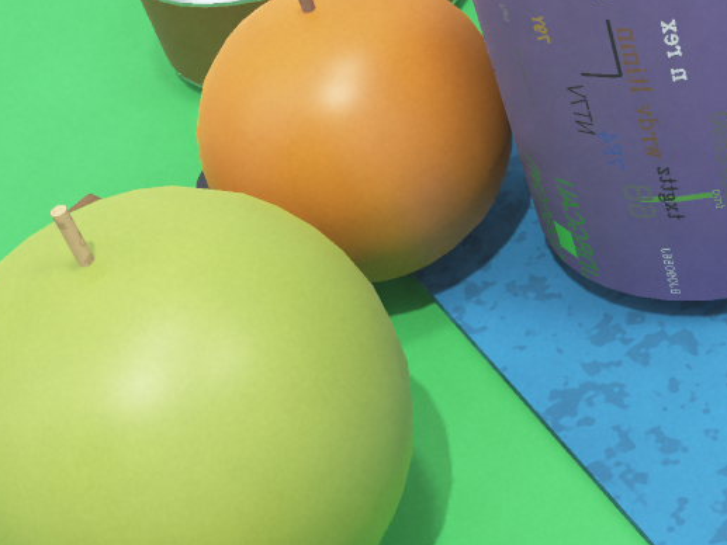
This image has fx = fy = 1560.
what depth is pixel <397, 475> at around 24.2 cm
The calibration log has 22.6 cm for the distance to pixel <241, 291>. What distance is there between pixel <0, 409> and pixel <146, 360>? around 2.3 cm
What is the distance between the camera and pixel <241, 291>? 22.6 cm
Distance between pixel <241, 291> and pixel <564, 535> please around 7.3 cm
